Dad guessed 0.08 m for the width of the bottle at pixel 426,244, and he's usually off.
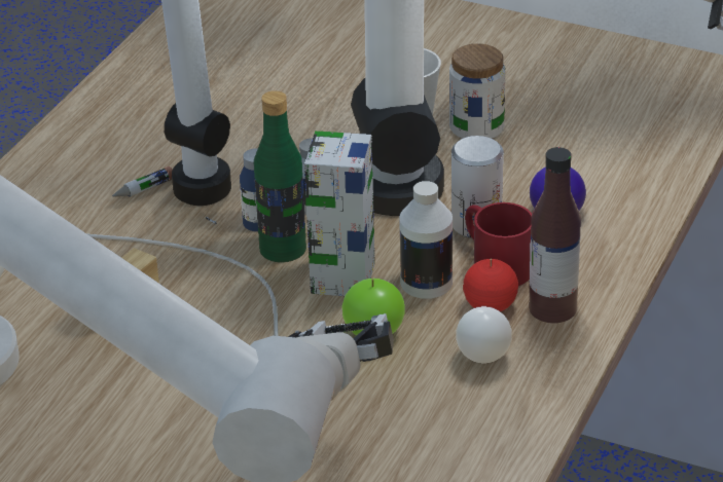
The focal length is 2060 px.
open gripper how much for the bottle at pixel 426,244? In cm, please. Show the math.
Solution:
Depth ≈ 252.5 cm
Opposite edges: (400, 239), (452, 239)
Size in the image = 452 - 400 = 52 px
Physical size = depth · size in the image / focal length = 252.5 · 52 / 2060 = 6.4 cm
